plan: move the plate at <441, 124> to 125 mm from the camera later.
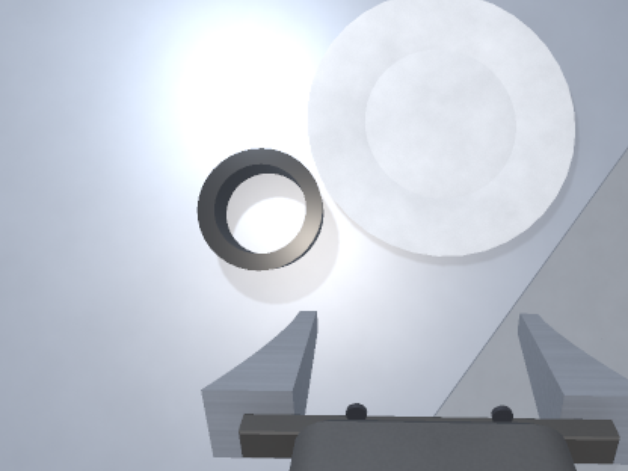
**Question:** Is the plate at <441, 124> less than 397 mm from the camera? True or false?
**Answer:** false

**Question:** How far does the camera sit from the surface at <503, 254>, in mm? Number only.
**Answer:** 473

